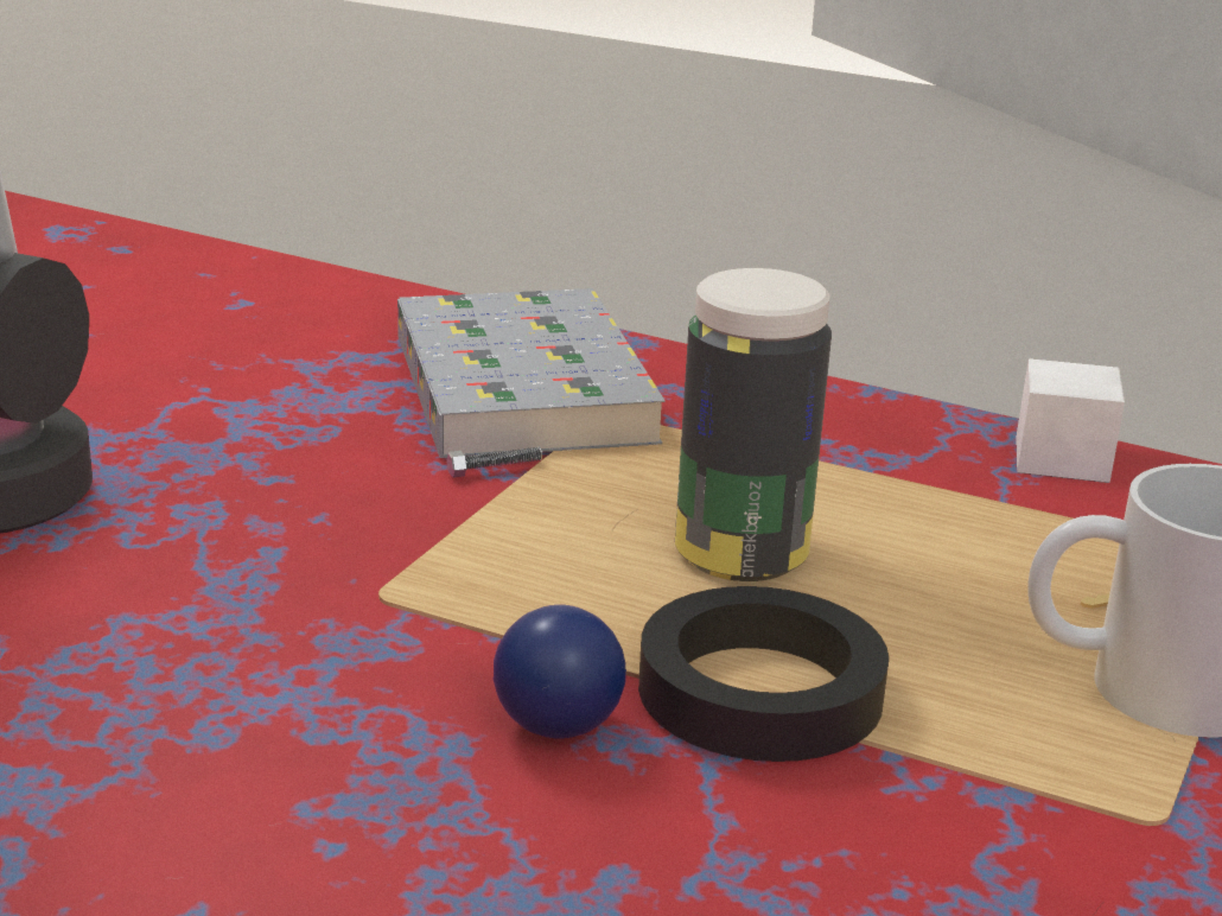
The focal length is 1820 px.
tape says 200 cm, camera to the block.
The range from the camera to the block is 200 cm.
